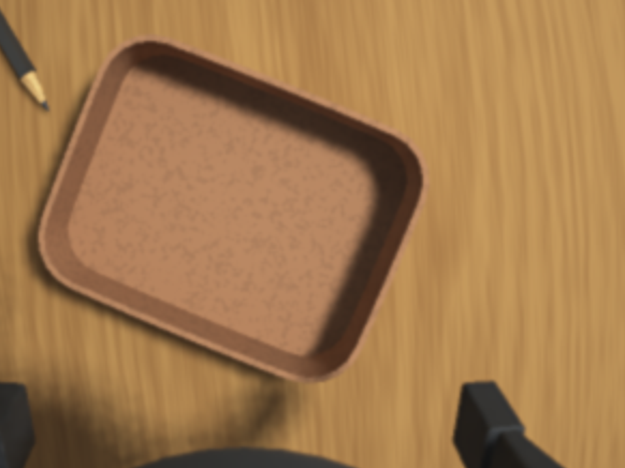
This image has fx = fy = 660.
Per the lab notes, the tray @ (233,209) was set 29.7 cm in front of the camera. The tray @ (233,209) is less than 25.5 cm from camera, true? nope
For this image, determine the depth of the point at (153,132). 29.2 cm
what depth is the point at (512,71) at 30.2 cm
